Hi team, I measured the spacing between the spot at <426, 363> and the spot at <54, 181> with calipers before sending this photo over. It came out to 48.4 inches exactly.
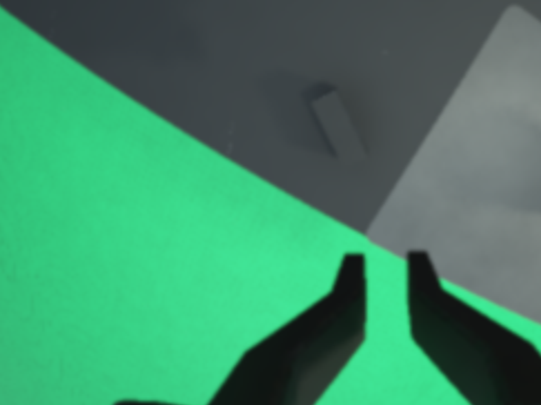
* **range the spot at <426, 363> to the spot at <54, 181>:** 48.4 inches
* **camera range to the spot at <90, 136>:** 41.1 inches
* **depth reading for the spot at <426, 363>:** 40.5 inches
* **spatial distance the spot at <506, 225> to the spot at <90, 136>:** 41.2 inches
